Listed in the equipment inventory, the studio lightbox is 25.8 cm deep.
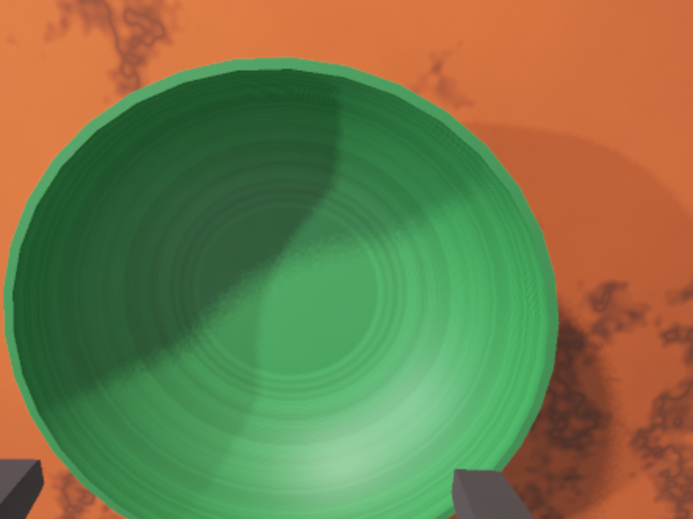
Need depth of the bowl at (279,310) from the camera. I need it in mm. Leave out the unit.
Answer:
227
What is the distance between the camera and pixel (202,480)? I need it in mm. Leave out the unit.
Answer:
219
